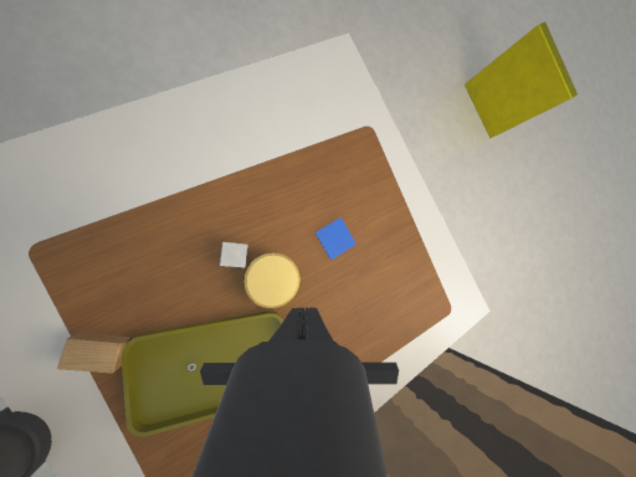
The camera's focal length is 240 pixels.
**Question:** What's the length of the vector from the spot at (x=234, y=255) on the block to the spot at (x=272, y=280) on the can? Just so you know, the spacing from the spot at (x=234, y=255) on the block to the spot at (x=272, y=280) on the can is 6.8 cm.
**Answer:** 6.8 cm

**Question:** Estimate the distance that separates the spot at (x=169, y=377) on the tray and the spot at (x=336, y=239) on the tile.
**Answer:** 32.9 cm

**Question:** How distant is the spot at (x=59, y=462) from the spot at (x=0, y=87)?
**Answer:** 146.5 cm

